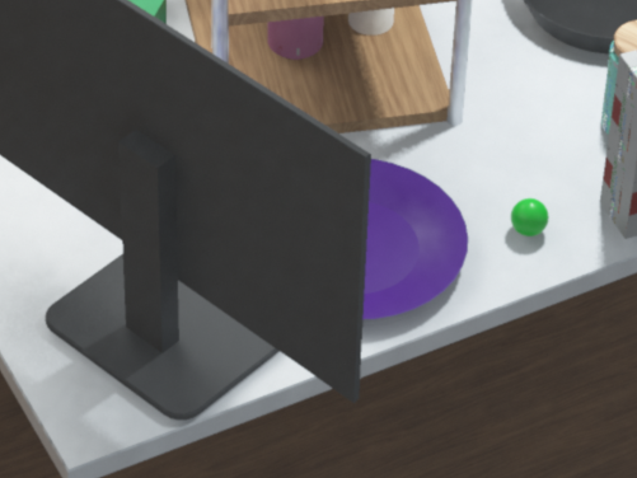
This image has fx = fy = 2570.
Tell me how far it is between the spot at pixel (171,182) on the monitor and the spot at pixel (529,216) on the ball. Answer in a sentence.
The distance from the spot at pixel (171,182) on the monitor to the spot at pixel (529,216) on the ball is 0.47 m.

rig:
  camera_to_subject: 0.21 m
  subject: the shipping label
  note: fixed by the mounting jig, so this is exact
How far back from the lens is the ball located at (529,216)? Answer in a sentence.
Measured from the camera, the ball located at (529,216) is 2.84 m away.

